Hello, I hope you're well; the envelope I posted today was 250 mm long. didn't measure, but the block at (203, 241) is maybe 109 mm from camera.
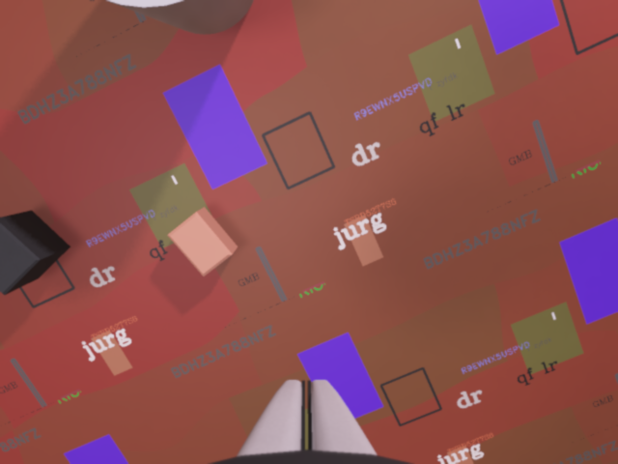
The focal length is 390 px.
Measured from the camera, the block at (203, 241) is 198 mm away.
